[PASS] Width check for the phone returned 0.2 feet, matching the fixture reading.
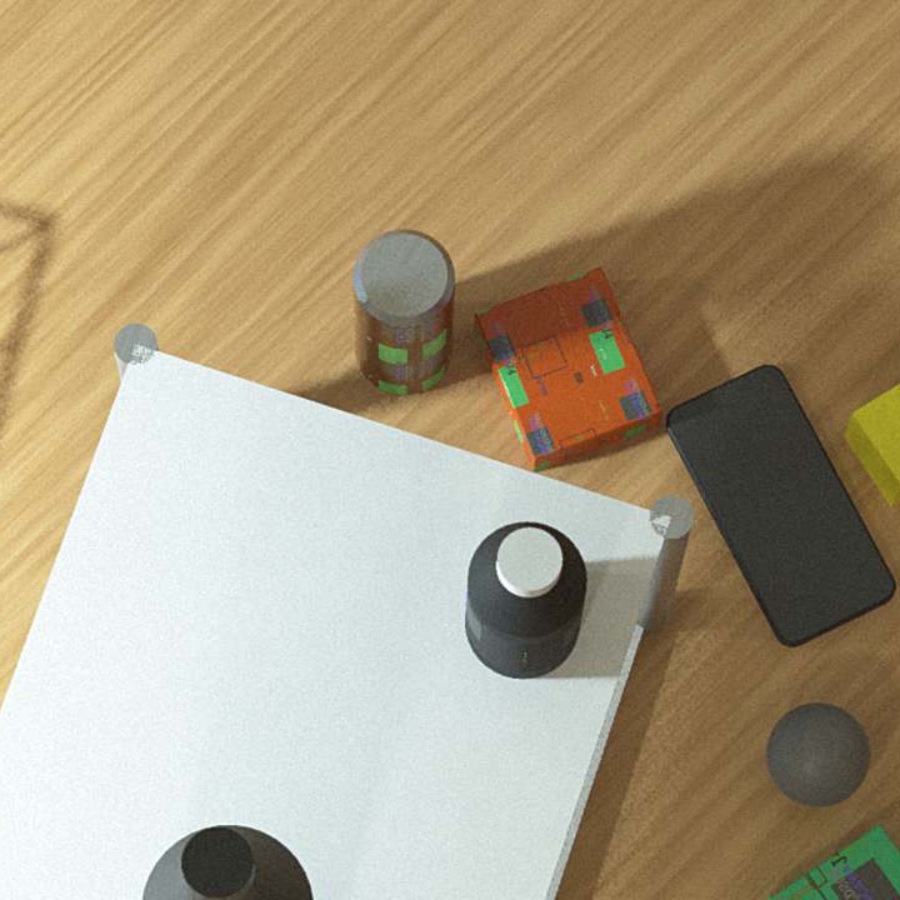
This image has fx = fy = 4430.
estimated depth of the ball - 6.5 feet
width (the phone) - 0.2 feet
